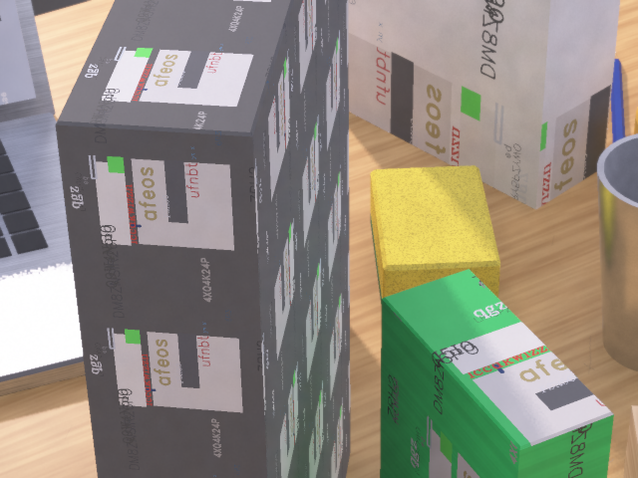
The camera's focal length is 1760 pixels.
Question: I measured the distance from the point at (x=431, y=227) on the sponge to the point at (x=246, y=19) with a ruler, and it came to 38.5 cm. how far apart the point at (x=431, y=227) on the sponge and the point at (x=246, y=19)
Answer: Based on your figure, 38.5 cm.

